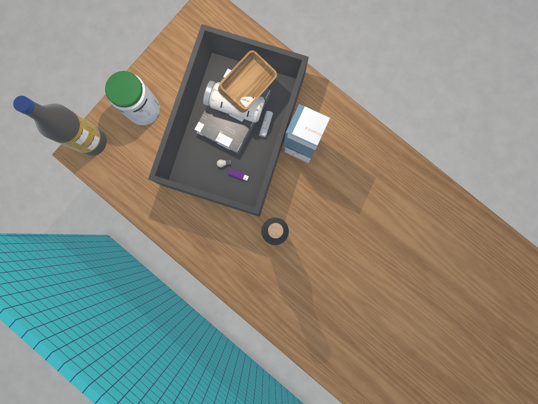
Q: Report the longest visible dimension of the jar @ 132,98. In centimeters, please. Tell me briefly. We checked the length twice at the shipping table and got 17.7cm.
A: 17.7cm.
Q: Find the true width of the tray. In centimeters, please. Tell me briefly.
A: 10.1cm
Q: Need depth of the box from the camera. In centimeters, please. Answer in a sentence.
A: It's 99.7cm away.
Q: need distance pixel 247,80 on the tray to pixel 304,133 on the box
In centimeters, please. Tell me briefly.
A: 24.9cm
